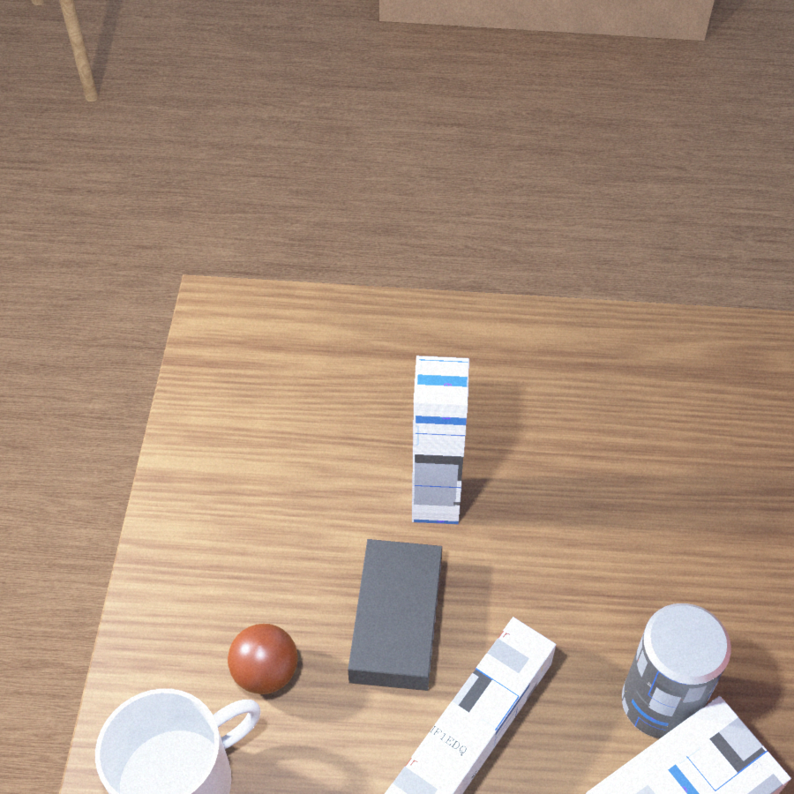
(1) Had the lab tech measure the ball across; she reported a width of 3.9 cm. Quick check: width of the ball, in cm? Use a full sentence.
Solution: Width-wise, the ball comes in at 3.9 cm.
